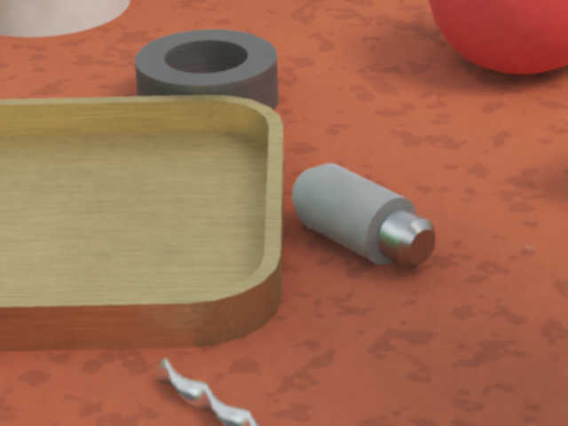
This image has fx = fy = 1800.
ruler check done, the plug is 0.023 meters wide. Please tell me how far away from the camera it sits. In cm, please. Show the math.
Actual span ≈ 2.3 cm (as stated)
Edge pixels: (348, 248), (379, 185)
Span in the image = √((379 - 348)² + (248 - 185)²) = 70 px
Distance = focal length · actual span / span in the image = 1800 · 2.3 / 70 = 59.1 cm
